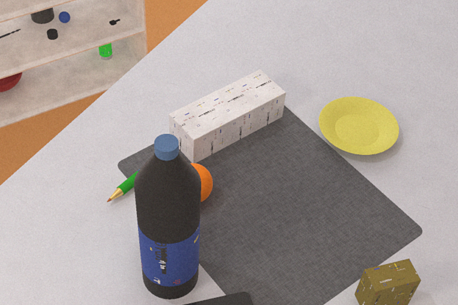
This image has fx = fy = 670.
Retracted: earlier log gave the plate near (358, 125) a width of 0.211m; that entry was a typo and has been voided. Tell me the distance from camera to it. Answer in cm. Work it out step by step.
Actual span ≈ 14.9 cm
Opposite edges: (319, 115), (397, 135)
Span in the image = √((397 − 319)² + (135 − 115)²) = 81 px
Distance = focal length × actual span / span in the image = 670 × 14.9 / 81 = 123.2 cm
